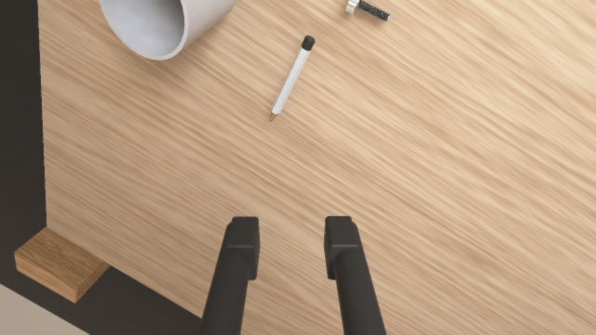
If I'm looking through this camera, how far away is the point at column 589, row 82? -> 26.2 centimeters
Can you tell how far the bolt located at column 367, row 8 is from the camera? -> 26.9 centimeters
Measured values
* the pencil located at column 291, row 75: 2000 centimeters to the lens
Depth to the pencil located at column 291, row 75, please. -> About 32.4 centimeters, going by the photo. Is 2000 centimeters a typo?
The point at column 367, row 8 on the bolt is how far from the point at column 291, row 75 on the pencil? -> 9.2 centimeters
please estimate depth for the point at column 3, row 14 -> 145.4 centimeters
